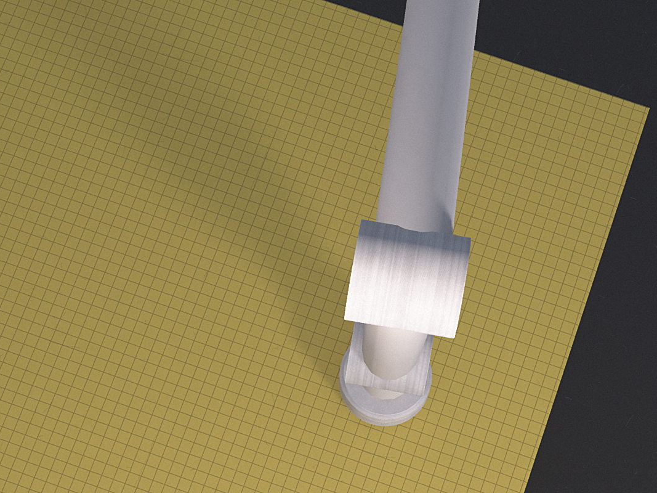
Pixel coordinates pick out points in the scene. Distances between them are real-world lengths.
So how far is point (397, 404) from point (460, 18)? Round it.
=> About 0.6 metres.
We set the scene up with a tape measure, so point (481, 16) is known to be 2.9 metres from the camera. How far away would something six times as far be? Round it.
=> 17.4 metres.
